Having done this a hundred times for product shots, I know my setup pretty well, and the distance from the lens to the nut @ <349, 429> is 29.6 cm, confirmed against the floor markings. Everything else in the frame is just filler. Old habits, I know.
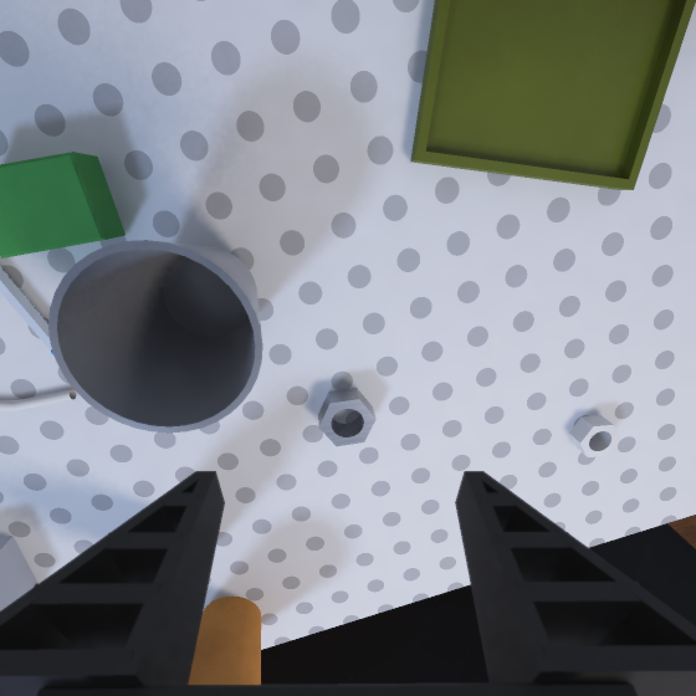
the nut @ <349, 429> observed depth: 29.6 cm
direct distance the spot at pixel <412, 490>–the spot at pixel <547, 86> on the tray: 29.1 cm
